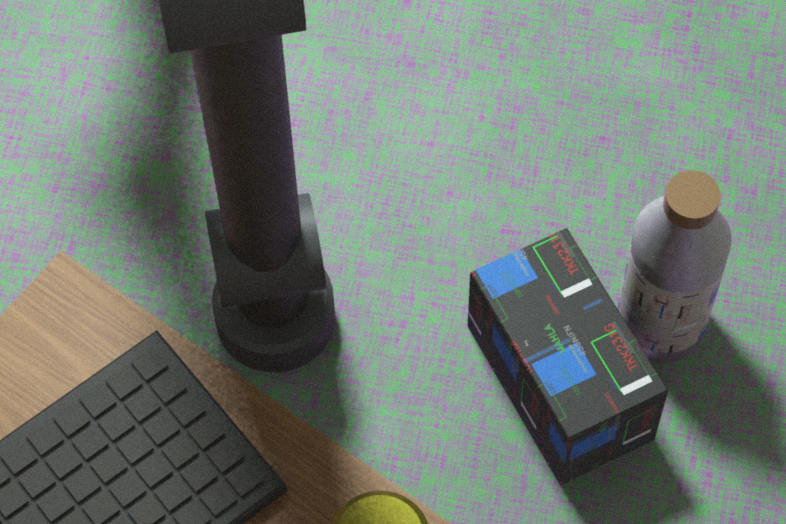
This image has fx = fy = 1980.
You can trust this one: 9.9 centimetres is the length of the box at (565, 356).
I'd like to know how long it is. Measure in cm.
9.9 cm.
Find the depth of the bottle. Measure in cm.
That's 80 cm.
